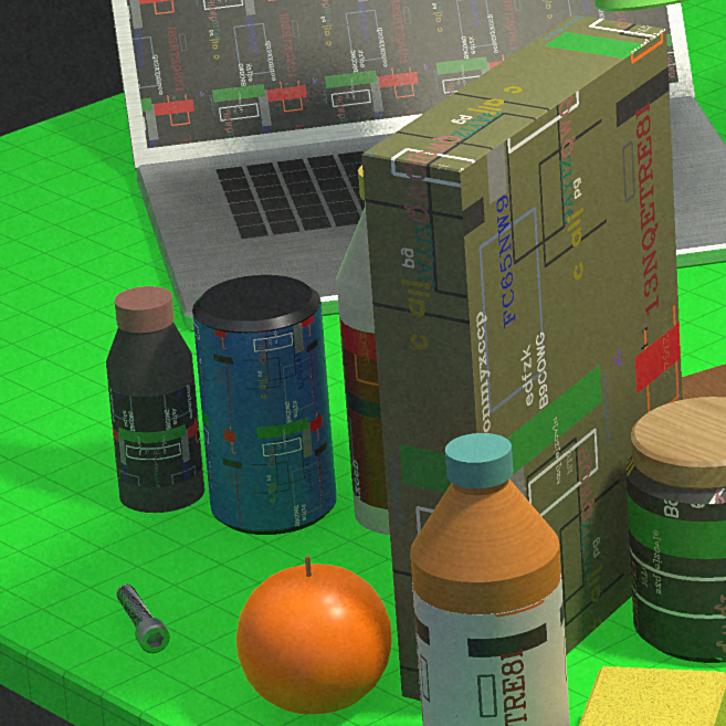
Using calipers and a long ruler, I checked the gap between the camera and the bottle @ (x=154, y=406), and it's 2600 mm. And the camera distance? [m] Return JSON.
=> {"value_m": 2.6}
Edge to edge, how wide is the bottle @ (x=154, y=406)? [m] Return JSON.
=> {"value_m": 0.05}
